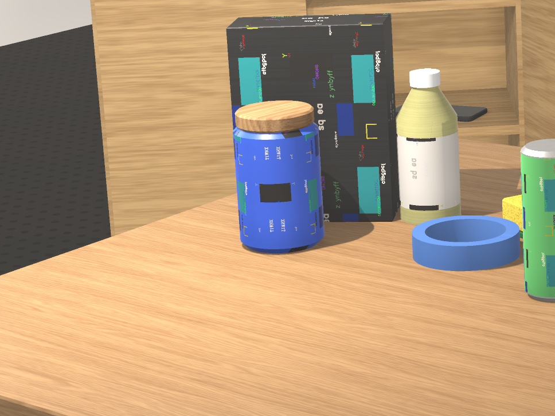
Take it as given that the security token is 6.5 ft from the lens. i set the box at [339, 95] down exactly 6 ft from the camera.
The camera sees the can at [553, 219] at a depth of 5.2 ft.
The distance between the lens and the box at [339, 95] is 6 ft.
